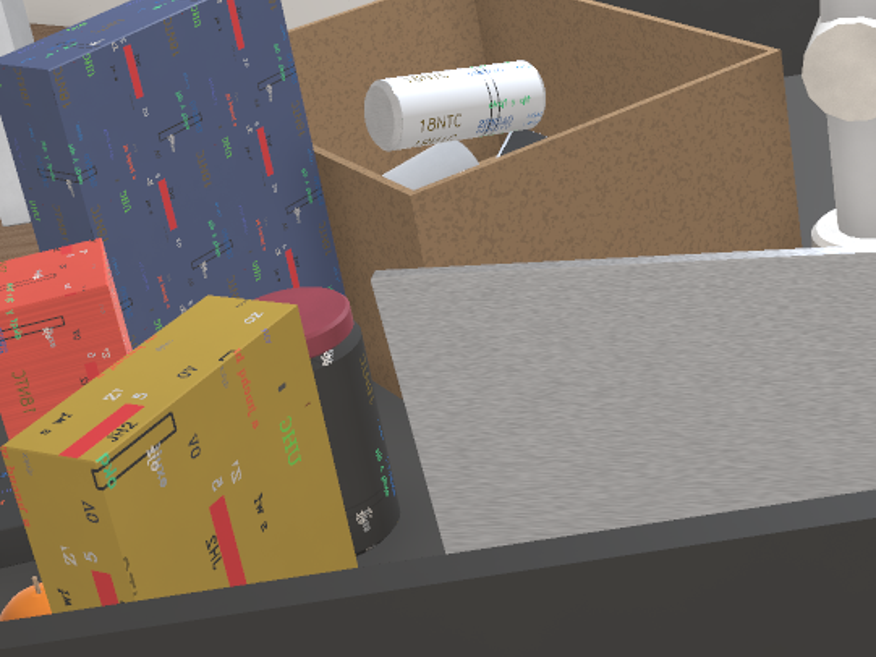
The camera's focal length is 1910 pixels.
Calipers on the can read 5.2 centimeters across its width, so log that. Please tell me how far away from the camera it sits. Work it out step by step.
Actual span ≈ 5.2 cm (as stated)
Edge pixels: (449, 69), (459, 138)
Span in the image = sqrt((459 - 449)^2 + (138 - 69)^2) = 70 px
Distance from the camera = focal length * actual span / span in the image = 1910 * 5.2 / 70 = 141.9 cm
